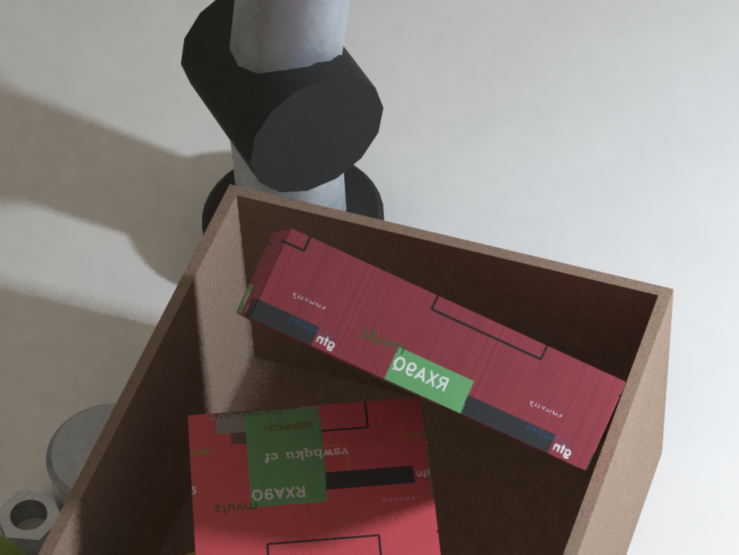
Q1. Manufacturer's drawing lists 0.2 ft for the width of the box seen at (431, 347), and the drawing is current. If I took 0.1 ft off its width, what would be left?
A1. Going by the figure you gave, it's 0.1 ft.

